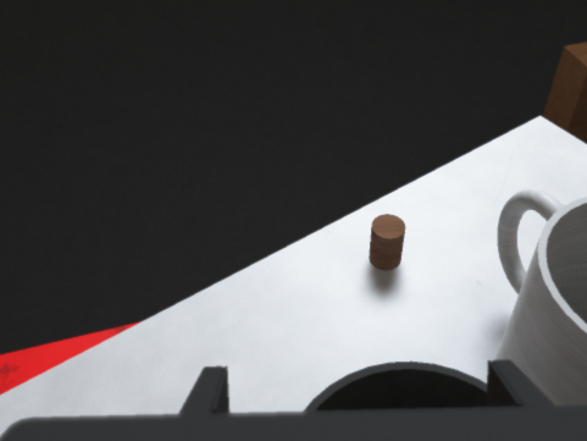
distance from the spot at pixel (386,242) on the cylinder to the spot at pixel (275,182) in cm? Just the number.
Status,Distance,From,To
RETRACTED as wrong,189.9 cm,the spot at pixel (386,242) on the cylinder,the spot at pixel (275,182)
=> 148.5
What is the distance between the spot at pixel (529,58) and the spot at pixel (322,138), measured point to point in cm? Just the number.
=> 88.6
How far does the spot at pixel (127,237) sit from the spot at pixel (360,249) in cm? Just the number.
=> 140
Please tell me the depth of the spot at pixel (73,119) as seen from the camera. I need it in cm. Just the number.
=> 205.7
